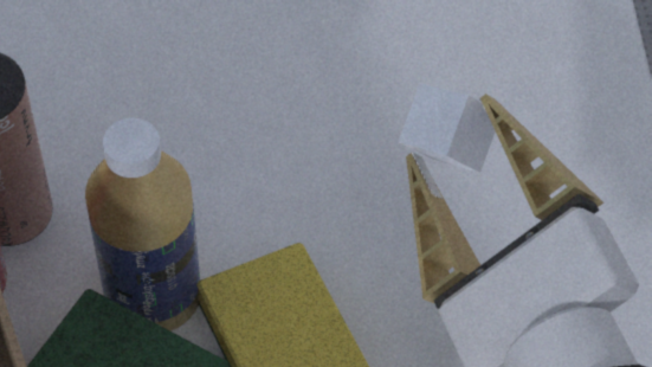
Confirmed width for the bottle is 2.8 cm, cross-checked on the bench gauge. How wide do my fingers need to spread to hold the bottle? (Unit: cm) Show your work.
Real size ≈ 2.8 cm (from the question)
No estimate is needed, so the answer is 2.8 cm.
